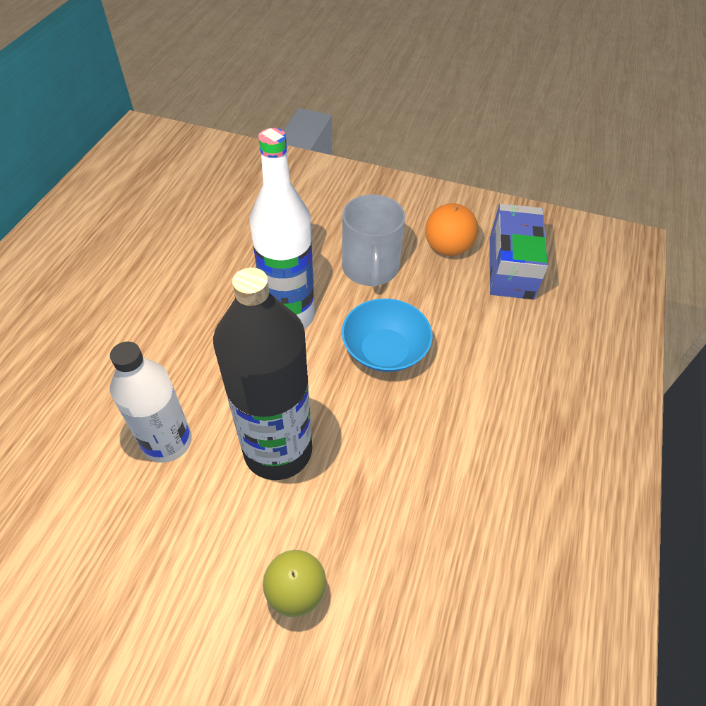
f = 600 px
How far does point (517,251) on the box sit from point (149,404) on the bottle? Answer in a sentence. From point (149,404) on the bottle to point (517,251) on the box it is 55.7 cm.
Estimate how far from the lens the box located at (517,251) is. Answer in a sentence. The camera is separated from the box located at (517,251) by 88 cm.
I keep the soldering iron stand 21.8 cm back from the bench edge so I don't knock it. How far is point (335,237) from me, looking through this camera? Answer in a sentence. The camera is separated from point (335,237) by 99.5 cm.
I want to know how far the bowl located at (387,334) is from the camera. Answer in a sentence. The z-distance from the camera to the bowl located at (387,334) is 87.1 cm.
